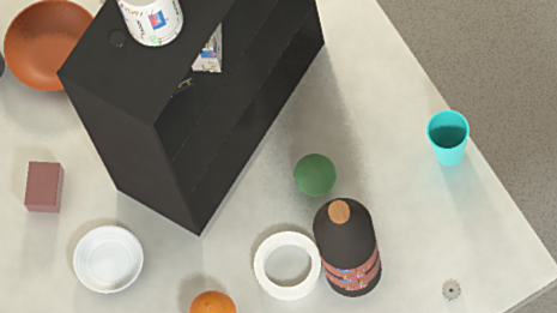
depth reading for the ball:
12.6 ft
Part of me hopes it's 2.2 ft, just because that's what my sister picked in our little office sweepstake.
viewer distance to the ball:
12.6 ft
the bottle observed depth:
11.9 ft
